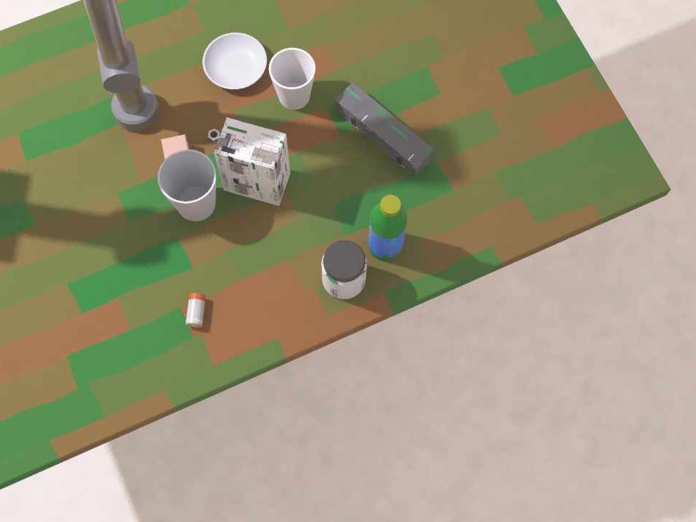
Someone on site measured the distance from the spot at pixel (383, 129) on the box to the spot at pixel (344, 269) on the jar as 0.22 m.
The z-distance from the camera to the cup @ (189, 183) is 1.32 m.
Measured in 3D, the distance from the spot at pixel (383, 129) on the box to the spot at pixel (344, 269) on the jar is 0.22 m.
